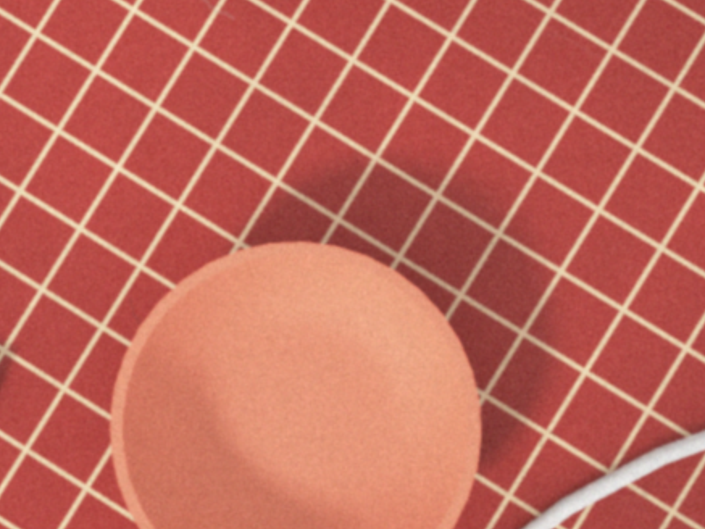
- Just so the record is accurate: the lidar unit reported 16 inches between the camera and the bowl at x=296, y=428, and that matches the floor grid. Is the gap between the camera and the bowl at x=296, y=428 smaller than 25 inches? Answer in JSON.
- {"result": true}
